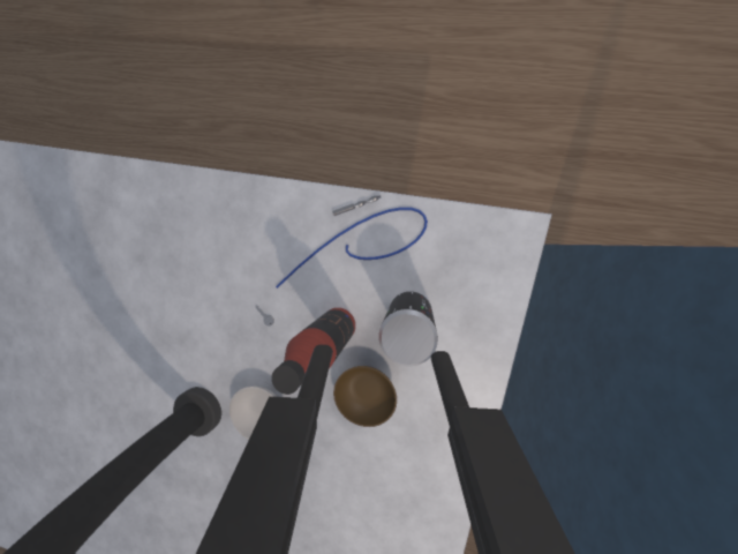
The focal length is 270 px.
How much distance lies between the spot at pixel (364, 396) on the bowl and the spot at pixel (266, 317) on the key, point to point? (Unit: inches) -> 8.4 inches
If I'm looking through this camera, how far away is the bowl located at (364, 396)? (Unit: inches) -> 17.3 inches
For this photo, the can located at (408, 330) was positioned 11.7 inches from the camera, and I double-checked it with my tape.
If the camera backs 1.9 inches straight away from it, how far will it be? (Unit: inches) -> 13.6 inches
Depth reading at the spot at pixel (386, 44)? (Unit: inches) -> 47 inches
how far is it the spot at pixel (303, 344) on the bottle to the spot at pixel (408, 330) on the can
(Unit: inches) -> 4.7 inches
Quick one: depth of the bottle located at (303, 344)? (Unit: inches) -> 11.8 inches
